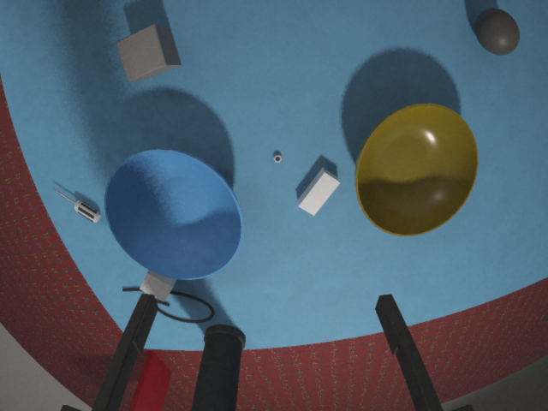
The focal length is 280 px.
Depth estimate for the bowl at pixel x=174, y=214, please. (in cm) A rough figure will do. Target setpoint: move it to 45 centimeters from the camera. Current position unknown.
About 40 centimeters from the camera.
